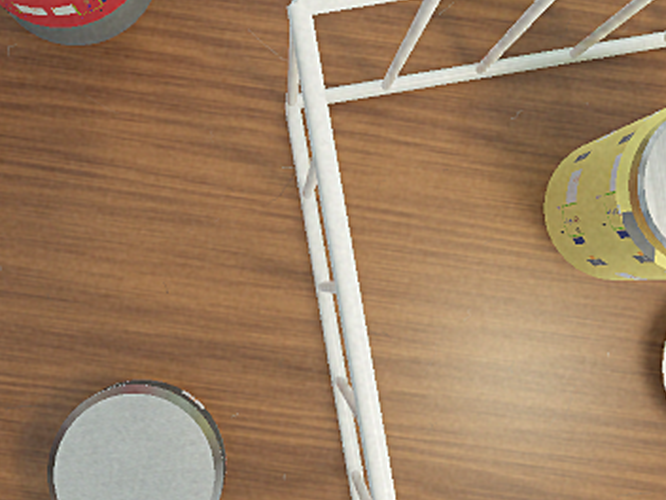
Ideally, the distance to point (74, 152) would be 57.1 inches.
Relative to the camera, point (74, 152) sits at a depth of 22 inches.
